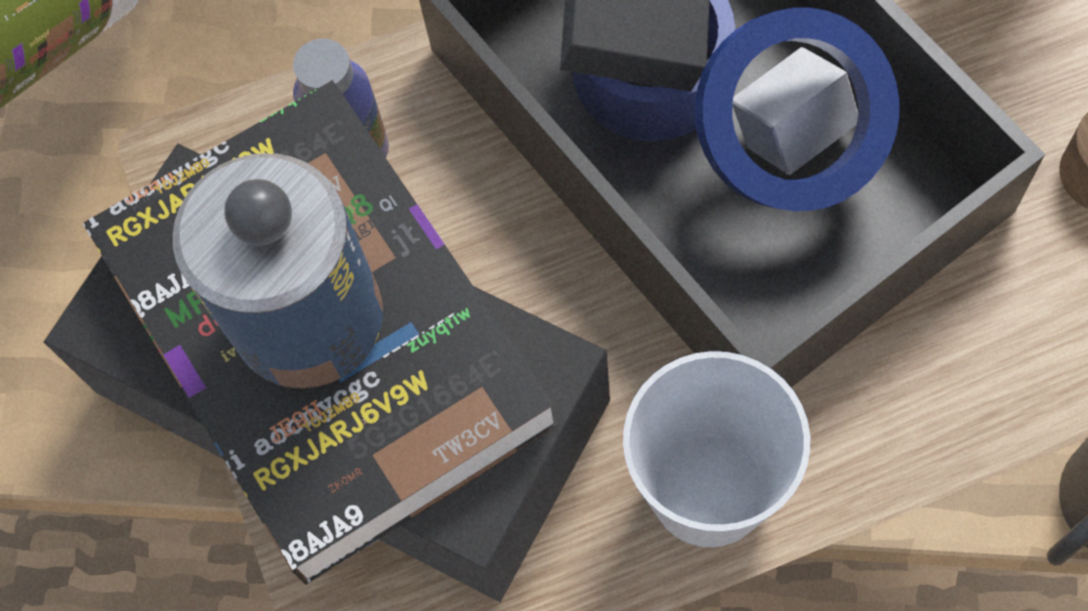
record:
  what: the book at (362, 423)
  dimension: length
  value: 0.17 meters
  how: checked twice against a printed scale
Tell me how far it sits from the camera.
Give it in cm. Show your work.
Actual size ≈ 17.0 cm, as given
Opposite edges: (216, 146), (432, 504)
Size in the image = √((432 - 216)² + (504 - 146)²) = 418 px
Focal length ≈ 1600 px
Distance = focal length · actual size / size in the image = 1600 · 17.0 / 418 = 65.1 cm
